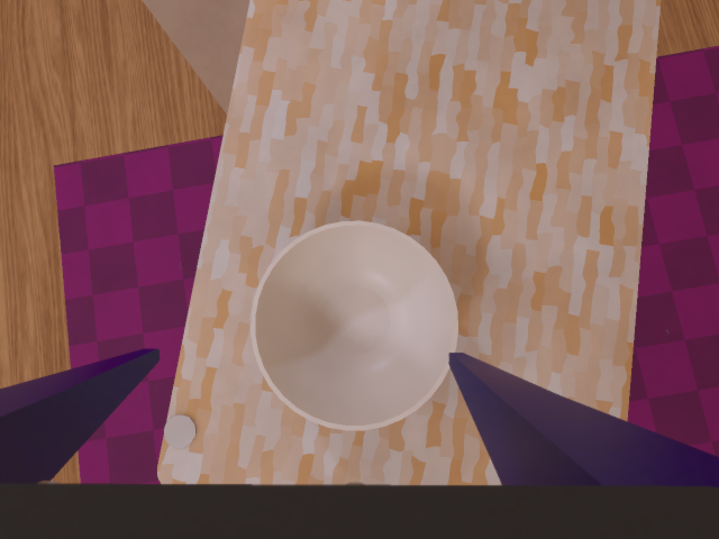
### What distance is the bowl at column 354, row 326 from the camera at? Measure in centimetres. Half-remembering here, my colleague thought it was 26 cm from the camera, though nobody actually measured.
approx. 28.9 cm

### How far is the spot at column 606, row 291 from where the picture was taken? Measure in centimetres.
approx. 29 cm

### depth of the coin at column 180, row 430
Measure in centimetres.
approx. 28.7 cm

